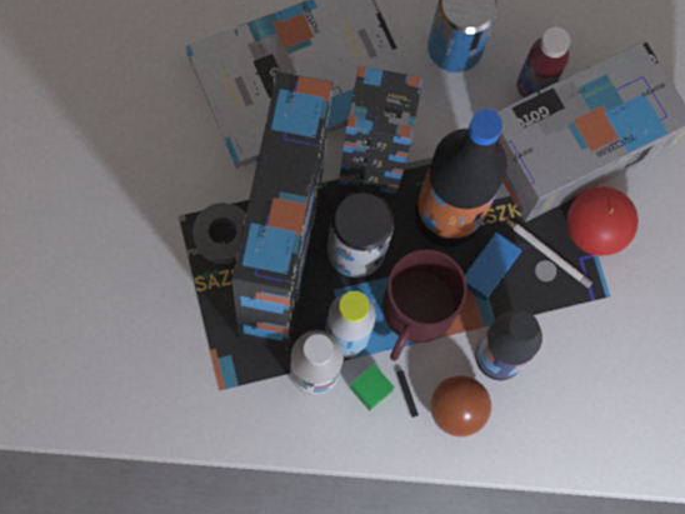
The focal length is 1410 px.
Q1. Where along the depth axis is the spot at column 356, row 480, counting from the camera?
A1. 7.4 ft

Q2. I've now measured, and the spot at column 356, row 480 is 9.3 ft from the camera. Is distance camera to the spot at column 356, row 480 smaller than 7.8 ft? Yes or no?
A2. No

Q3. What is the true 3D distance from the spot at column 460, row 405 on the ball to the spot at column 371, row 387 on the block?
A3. 0.4 ft

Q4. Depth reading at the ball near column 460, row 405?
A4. 6.2 ft

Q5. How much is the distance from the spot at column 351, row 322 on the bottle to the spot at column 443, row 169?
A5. 0.7 ft

